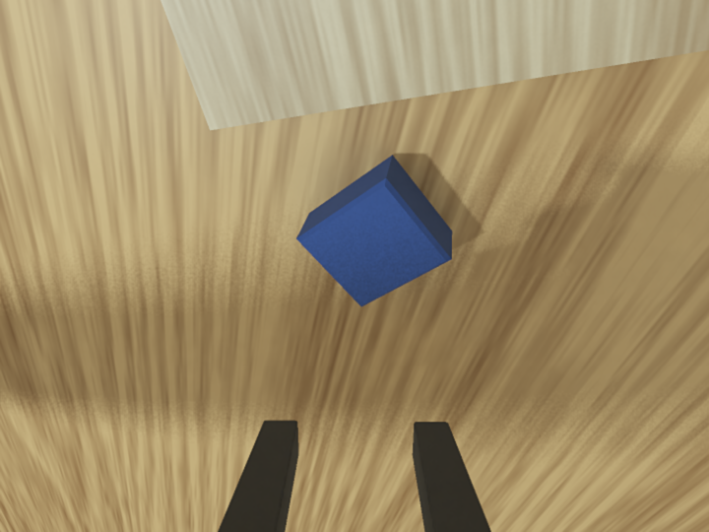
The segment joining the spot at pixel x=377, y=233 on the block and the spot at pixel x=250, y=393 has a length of 131 mm.
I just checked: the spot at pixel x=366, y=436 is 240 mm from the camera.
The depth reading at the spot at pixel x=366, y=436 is 240 mm.
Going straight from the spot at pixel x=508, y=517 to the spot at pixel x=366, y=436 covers 95 mm.
